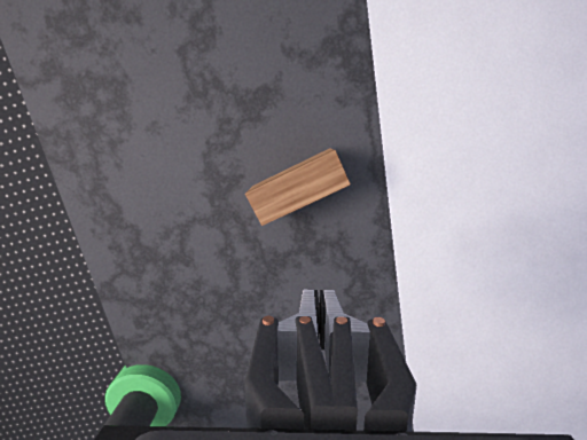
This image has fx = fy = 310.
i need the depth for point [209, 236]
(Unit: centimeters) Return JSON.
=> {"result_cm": 35.5}
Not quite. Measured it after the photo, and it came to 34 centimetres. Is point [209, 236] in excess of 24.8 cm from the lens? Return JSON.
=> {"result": true}
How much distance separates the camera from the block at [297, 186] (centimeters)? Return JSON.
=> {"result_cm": 27.6}
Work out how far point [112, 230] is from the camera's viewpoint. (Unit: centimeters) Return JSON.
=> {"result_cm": 34.1}
